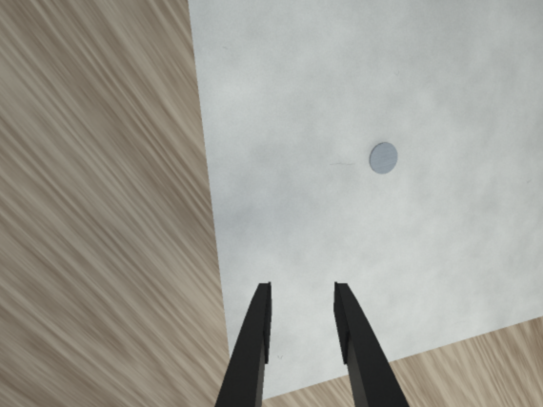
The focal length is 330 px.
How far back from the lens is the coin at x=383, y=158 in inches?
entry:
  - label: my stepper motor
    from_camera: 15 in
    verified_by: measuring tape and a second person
around 9.5 in
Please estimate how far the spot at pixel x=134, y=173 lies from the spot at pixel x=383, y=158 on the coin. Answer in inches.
around 6.7 in
